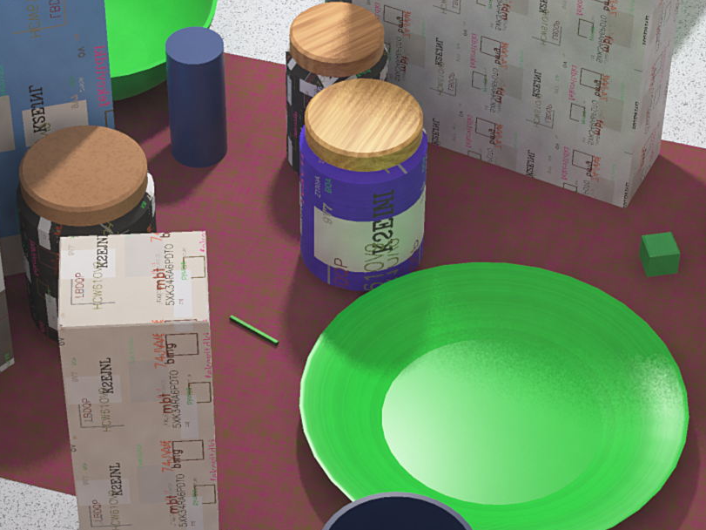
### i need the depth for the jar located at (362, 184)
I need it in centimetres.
about 141 cm

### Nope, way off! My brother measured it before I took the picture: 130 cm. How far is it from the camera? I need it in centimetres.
130 cm

